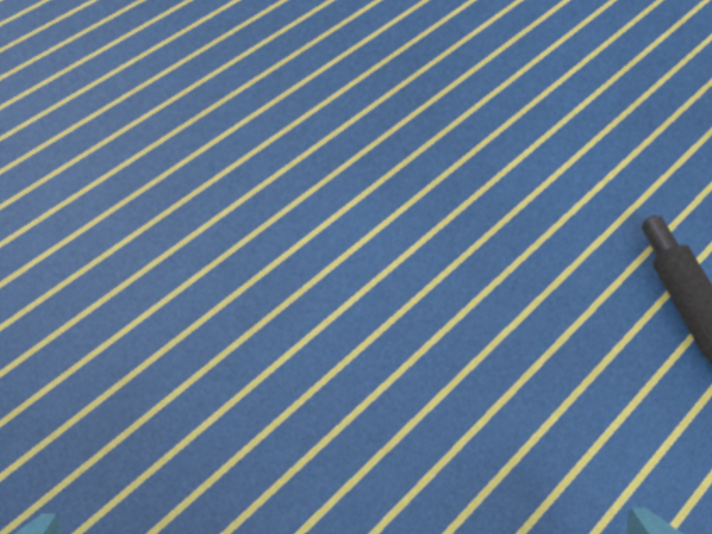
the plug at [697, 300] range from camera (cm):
17.9
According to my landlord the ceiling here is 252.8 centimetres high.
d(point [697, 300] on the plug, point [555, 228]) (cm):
3.8
